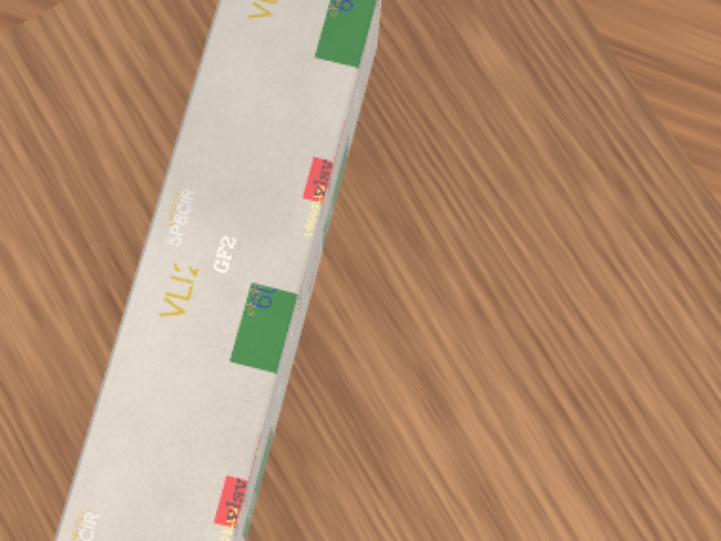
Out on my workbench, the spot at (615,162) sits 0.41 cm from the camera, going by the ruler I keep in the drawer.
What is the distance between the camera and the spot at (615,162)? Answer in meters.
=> I think there's been a mix-up: it looks like 0.41 m, not 0.41 cm.
